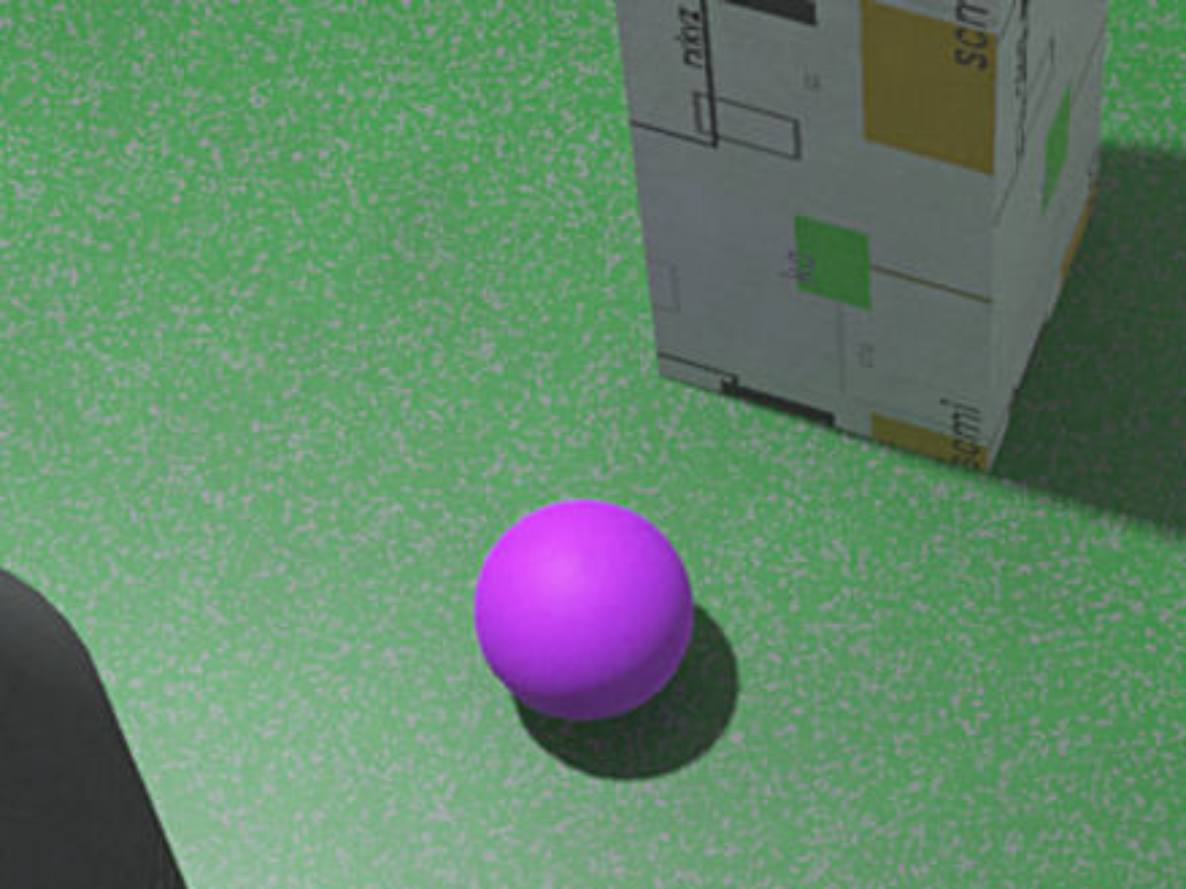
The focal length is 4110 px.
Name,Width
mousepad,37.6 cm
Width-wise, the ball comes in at 4.1 cm.
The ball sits 77.8 cm from the camera.
